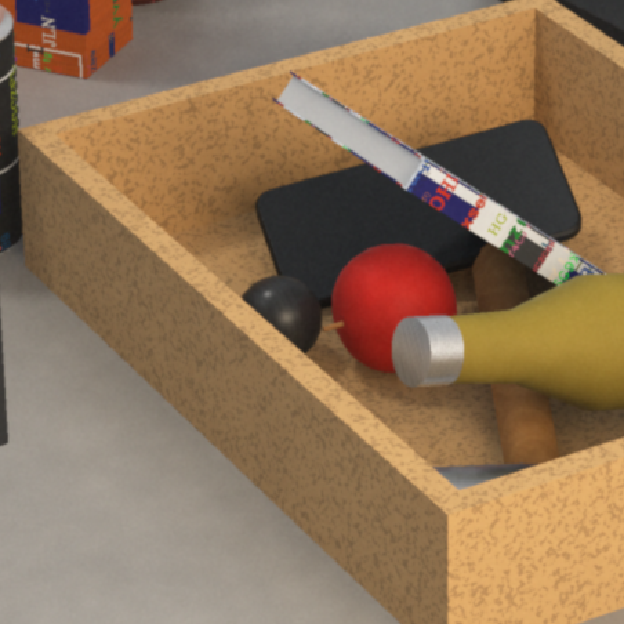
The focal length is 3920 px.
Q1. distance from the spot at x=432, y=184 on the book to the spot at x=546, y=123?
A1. approx. 0.32 m

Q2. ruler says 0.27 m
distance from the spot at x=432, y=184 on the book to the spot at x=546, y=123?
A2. 0.27 m

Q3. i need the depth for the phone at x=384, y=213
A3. approx. 1.59 m

